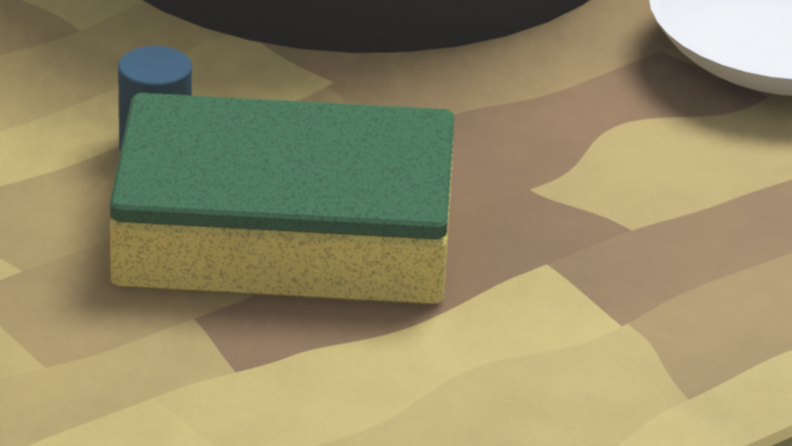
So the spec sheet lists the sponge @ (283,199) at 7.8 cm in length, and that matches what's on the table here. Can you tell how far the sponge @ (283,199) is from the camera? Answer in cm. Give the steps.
Physical size ≈ 7.8 cm (given)
Edges: (113, 188), (449, 207)
Size in the image = sqrt((449 - 113)^2 + (207 - 188)^2) = 337 px
Focal length ≈ 3480 px
Distance = focal length * physical size / size in the image = 3480 * 7.8 / 337 = 80.5 cm
